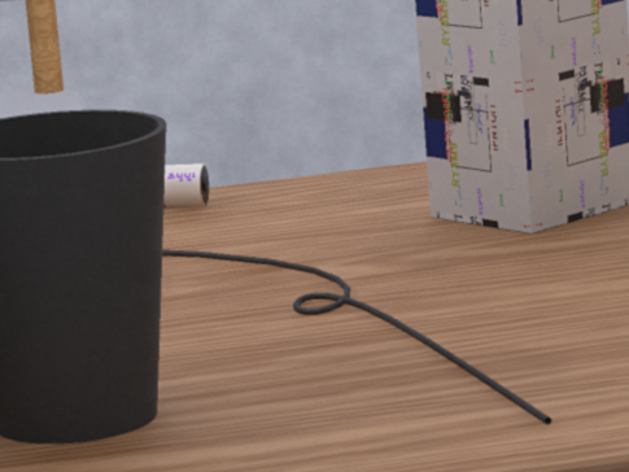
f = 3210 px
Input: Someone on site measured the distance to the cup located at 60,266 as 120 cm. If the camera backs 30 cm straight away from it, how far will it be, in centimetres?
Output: 150 cm
